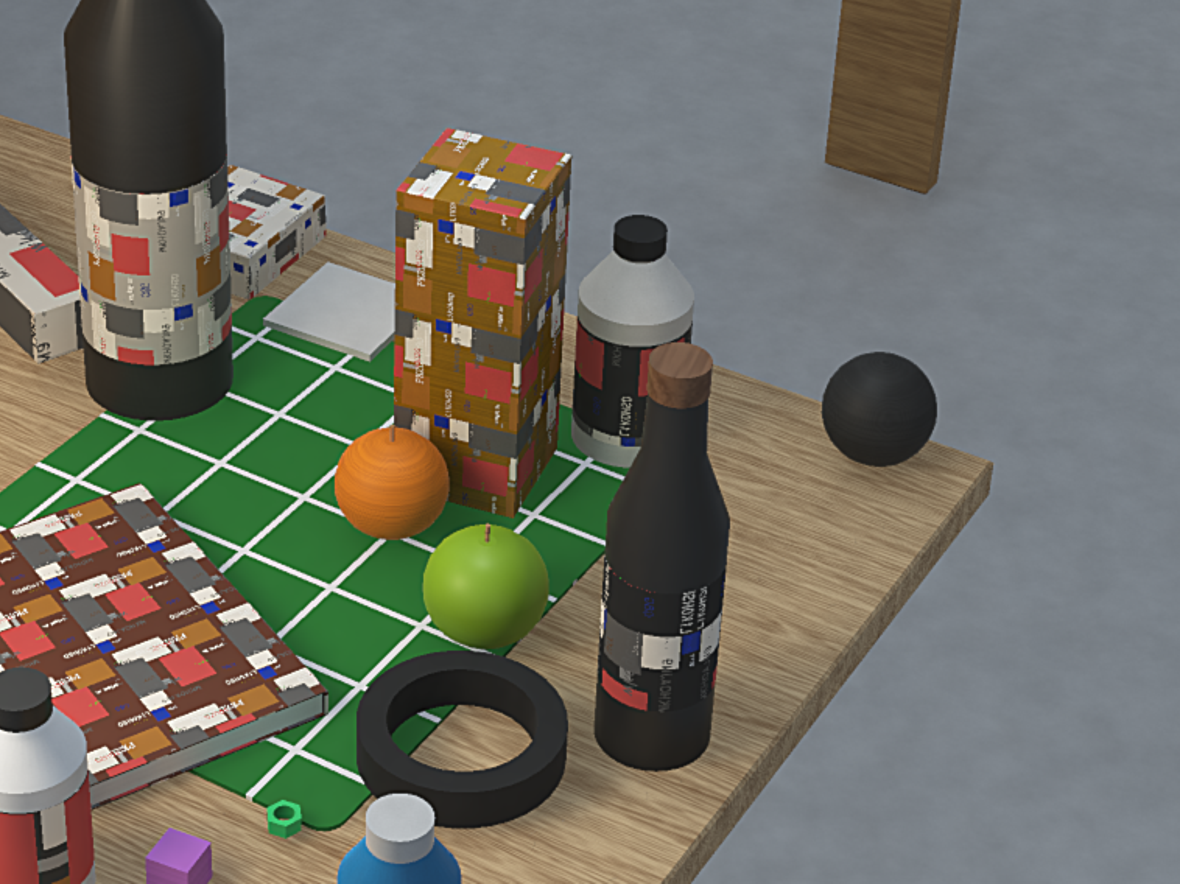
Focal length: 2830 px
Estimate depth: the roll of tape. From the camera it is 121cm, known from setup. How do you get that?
Depth = 121.0 cm (your figure)
Answer: 121.0 cm
